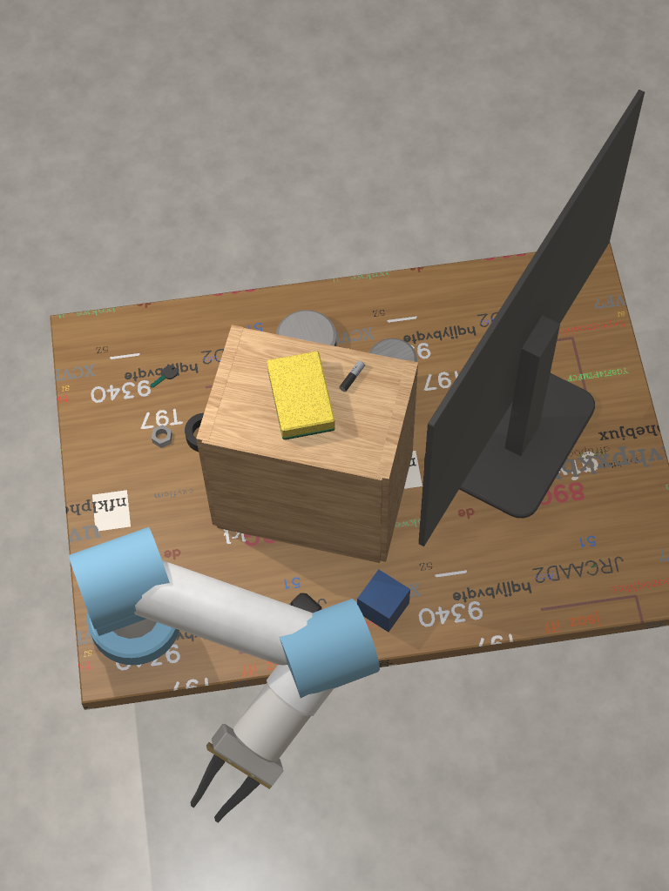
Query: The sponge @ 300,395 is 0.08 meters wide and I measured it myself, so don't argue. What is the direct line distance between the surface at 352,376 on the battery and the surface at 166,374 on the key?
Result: About 0.49 meters.
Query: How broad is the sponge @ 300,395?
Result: 0.08 meters.
